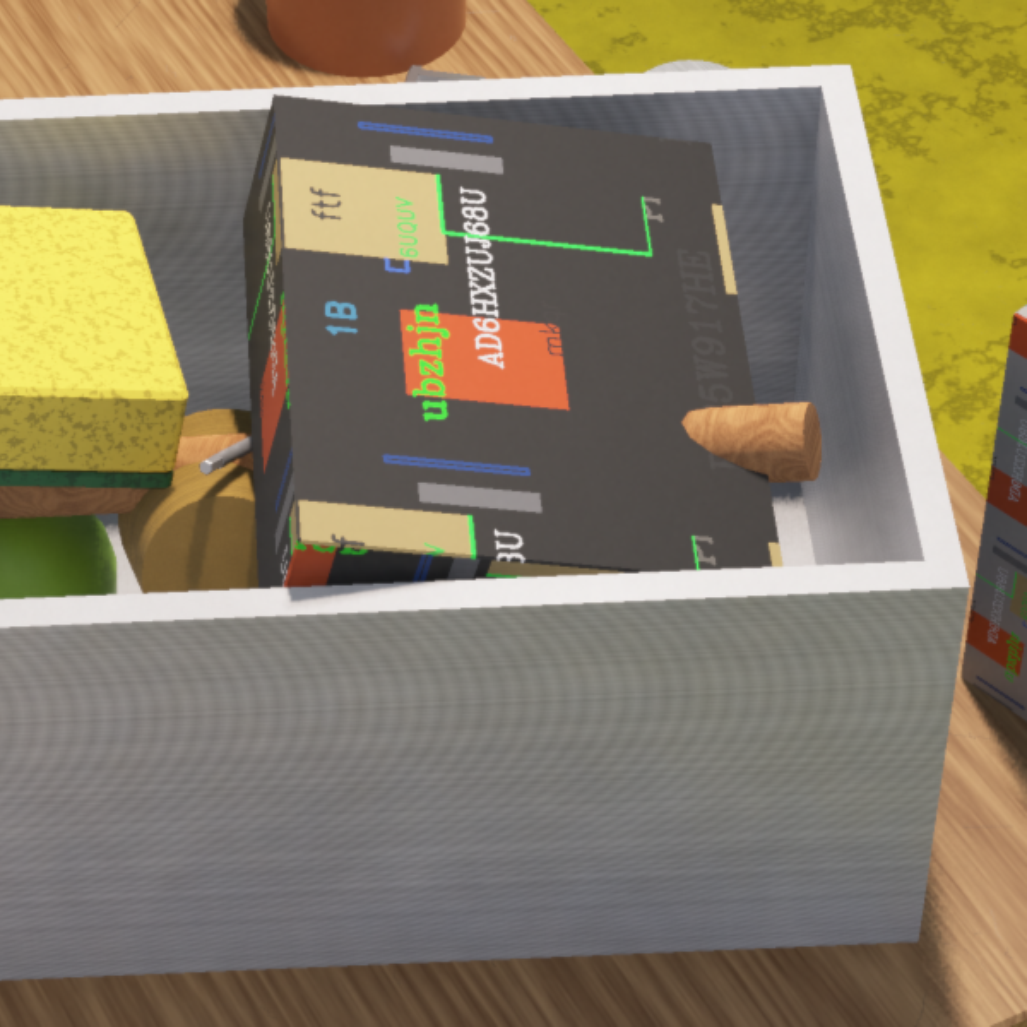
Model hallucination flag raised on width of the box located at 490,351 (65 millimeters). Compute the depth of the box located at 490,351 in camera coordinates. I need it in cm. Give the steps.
Real size ≈ 16.2 cm
Edge pixels: (249, 342), (740, 322)
Size in the image = sqrt((740 - 249)^2 + (342 - 322)^2) = 491 px
Focal length ≈ 3400 px
Distance = focal length * real size / size in the image = 3400 * 16.2 / 491 = 112.2 cm
